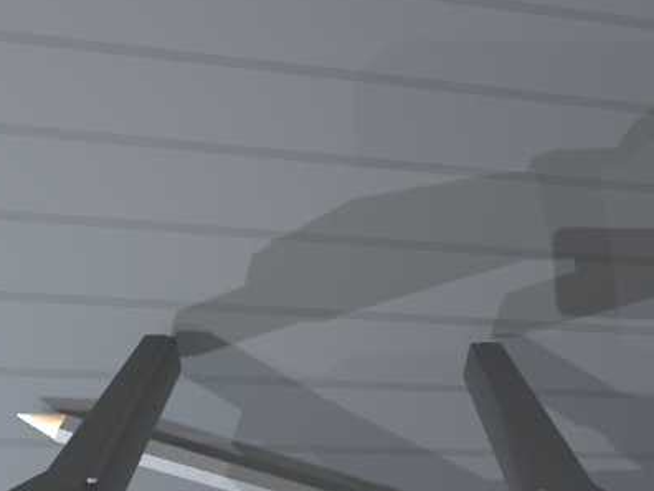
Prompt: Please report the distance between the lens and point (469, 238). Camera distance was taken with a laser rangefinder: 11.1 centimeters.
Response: I'll go with the given 11.1 centimeters.

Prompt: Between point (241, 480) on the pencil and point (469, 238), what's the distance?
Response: It comes to 9.4 centimeters.

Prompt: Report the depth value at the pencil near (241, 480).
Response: The depth is 10.8 centimeters.

